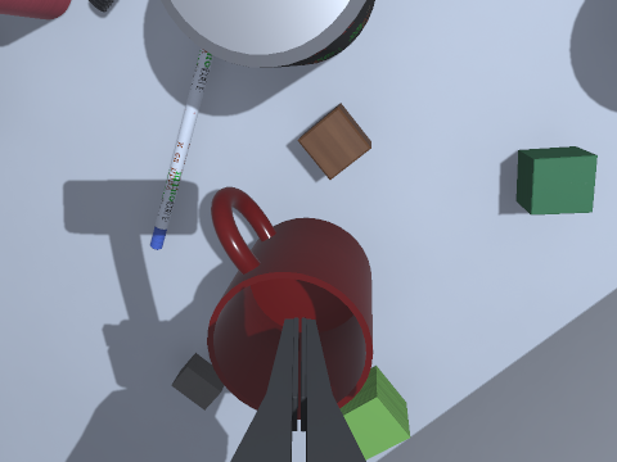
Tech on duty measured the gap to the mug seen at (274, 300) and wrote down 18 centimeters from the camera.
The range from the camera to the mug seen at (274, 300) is 18 centimeters.
